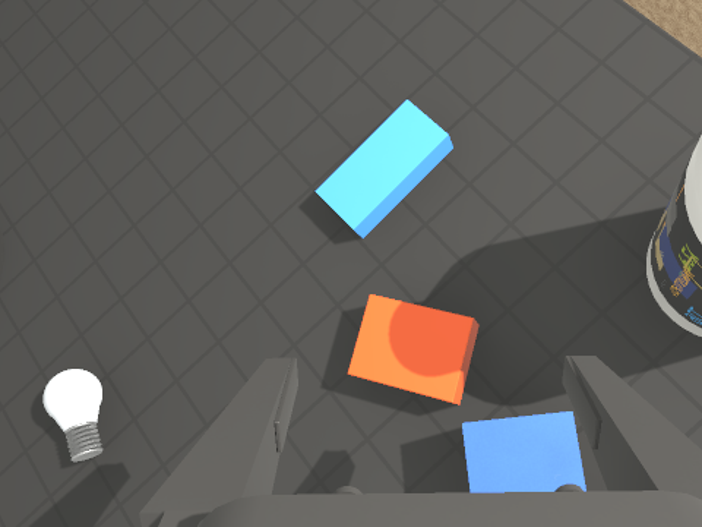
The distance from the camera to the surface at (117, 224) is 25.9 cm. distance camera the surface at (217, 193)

24.8 cm.

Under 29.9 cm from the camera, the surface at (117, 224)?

Yes.

